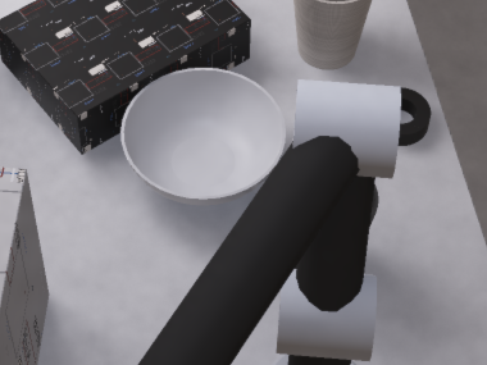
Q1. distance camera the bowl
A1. The z-distance from the camera to the bowl is 1.39m.

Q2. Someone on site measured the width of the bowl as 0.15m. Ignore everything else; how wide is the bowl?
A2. The span of the bowl from edge to edge is 0.15m.

